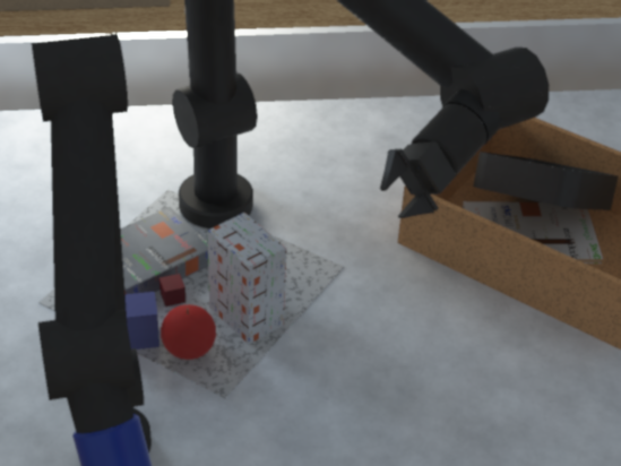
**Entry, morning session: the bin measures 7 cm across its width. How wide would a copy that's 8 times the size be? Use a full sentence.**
It works out to 56 cm.

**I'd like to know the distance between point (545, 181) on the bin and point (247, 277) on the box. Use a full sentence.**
Measured in 3D, the distance from point (545, 181) on the bin to point (247, 277) on the box is 56 cm.

